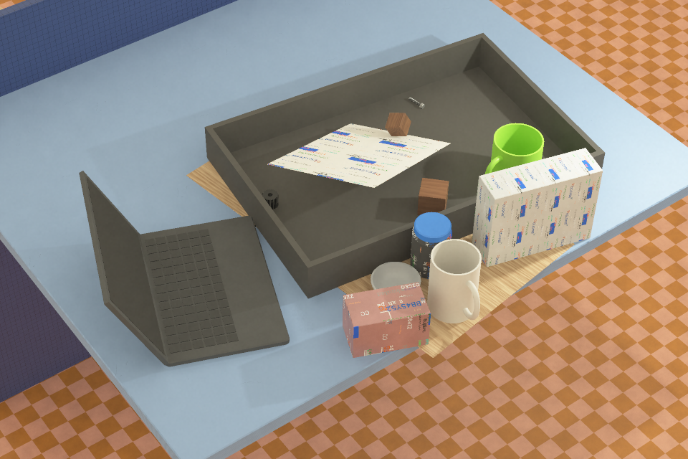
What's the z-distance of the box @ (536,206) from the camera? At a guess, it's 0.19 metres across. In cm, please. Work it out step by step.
Actual size ~ 21.7 cm
Edges: (474, 223), (598, 190)
Size in the image = sqrt((598 - 474)**2 + (223 - 190)**2) = 128 px
Focal length ~ 1410 px
Distance from the camera = focal length * actual size / size in the image = 1410 * 21.7 / 128 = 239.0 cm
